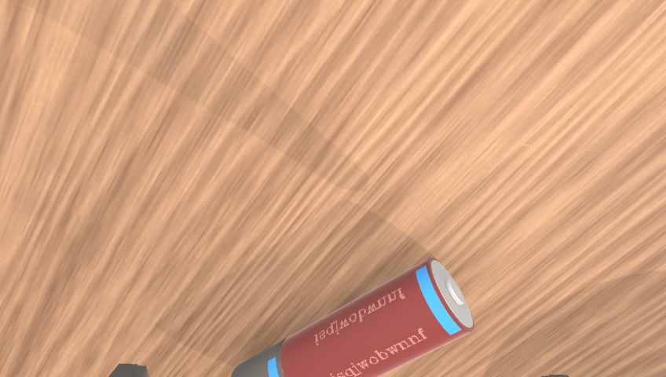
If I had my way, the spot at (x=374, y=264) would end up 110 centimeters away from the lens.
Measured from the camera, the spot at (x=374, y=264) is 13.3 centimeters away.
